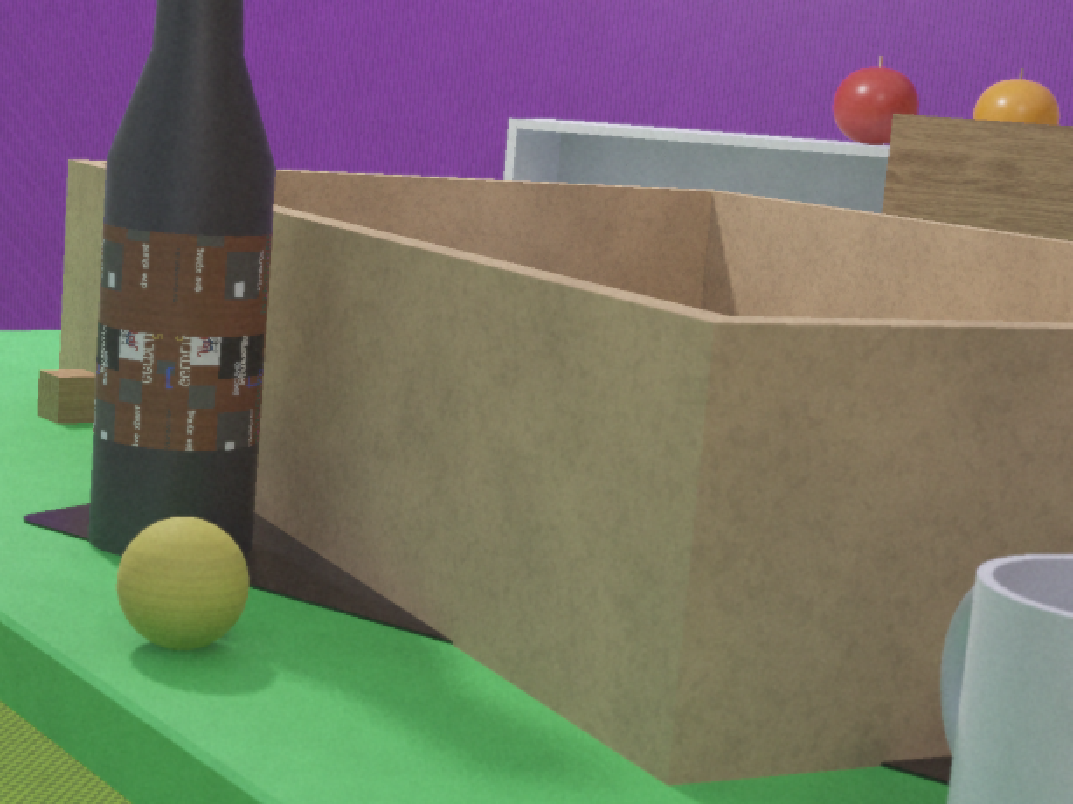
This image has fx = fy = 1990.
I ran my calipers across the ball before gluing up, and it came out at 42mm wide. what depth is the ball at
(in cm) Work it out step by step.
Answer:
Actual size = 4.2 cm (your figure)
Opposite edges: (135, 630), (229, 536)
Size in the image = √((229 − 135)² + (630 − 536)²) = 133 px
Distance from the camera = focal length × actual size ÷ size in the image = 1990 × 4.2 ÷ 133 = 62.8 cm
